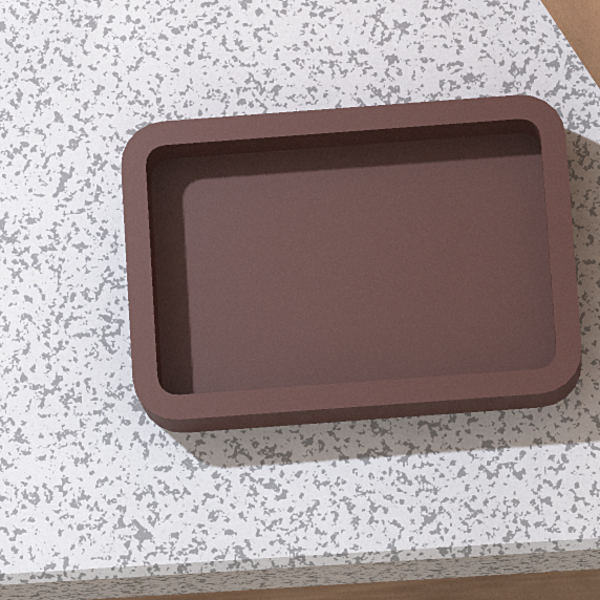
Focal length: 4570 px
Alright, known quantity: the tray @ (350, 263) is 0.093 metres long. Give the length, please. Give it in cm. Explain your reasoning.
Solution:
Physical span = 9.3 cm (given)
No estimate is needed, so the answer is 9.3 cm.
